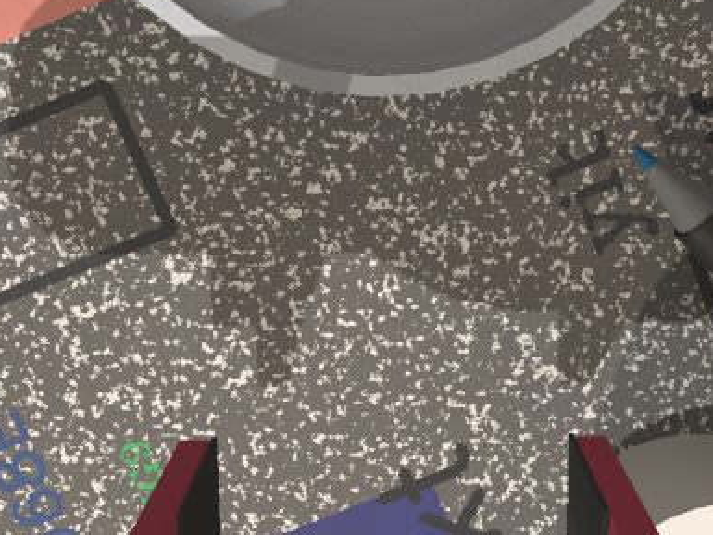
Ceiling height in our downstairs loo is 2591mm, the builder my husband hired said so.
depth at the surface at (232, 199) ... 185mm
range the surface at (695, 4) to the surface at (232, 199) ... 89mm
